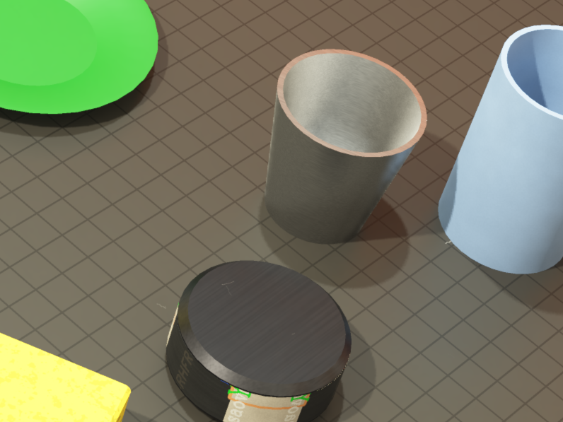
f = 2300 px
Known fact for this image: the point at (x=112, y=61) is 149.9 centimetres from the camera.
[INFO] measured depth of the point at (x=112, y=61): 149.9 centimetres
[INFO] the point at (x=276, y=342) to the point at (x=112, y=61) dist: 27.3 centimetres
